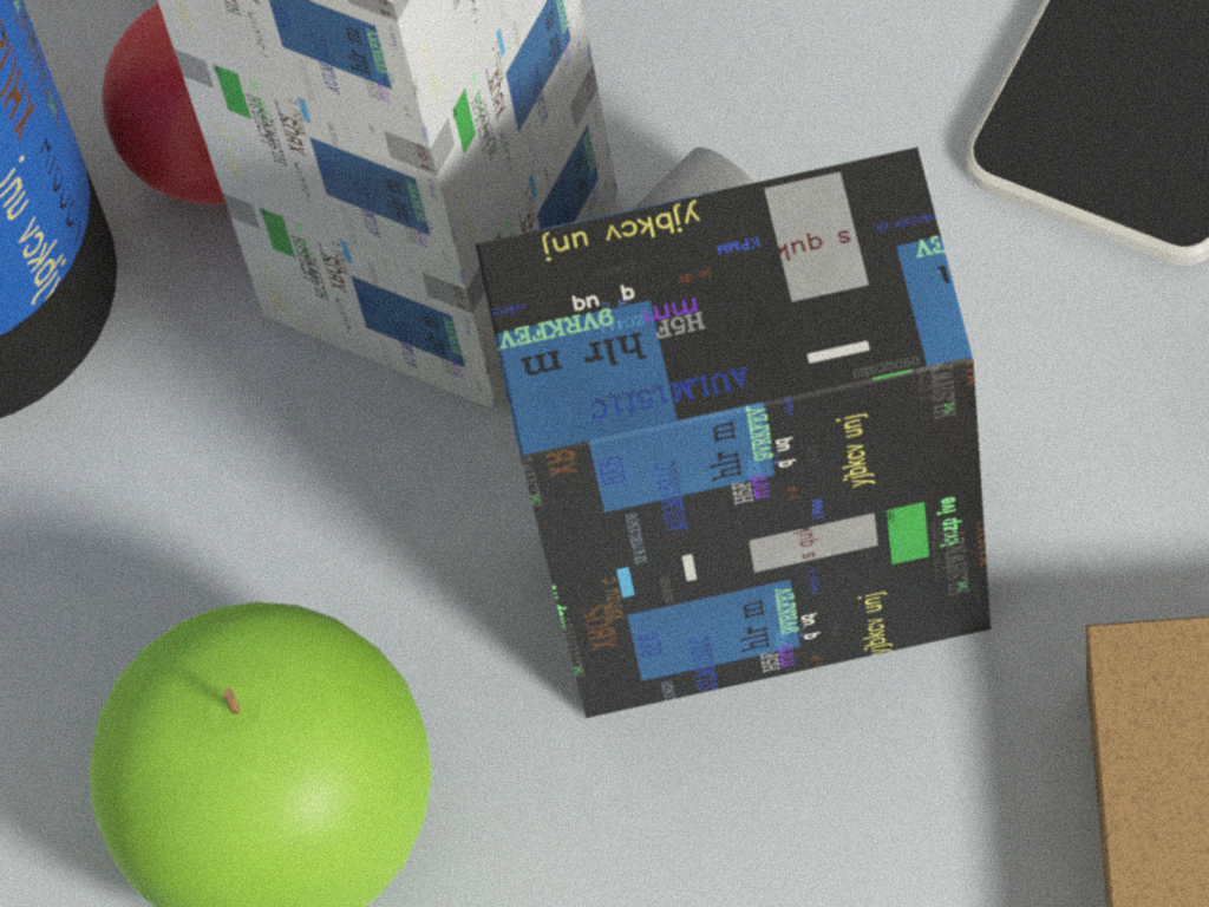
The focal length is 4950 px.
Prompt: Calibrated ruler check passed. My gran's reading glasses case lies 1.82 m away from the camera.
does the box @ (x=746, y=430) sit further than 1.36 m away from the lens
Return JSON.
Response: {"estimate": false}

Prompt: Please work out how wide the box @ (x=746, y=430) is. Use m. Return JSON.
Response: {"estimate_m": 0.11}

